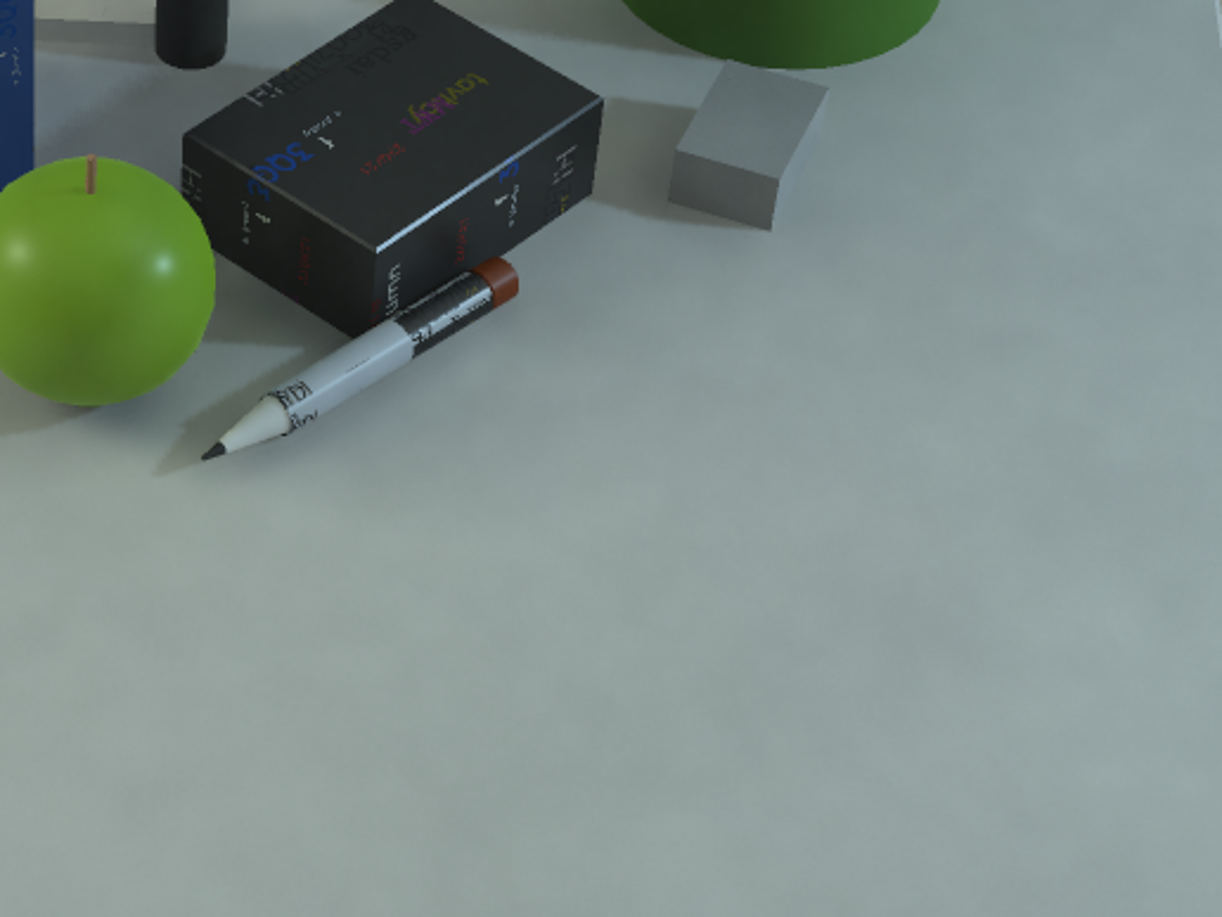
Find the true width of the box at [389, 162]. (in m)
0.095
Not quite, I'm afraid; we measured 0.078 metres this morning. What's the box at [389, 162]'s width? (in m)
0.078
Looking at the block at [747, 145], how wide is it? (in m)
0.025
